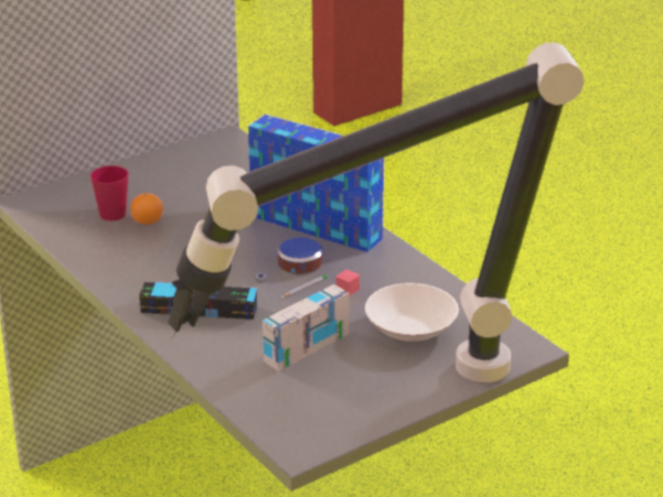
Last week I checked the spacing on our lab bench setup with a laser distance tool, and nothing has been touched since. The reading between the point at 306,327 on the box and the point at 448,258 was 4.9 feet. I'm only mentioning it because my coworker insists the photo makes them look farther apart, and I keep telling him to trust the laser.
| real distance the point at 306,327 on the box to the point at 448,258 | 4.9 feet. |
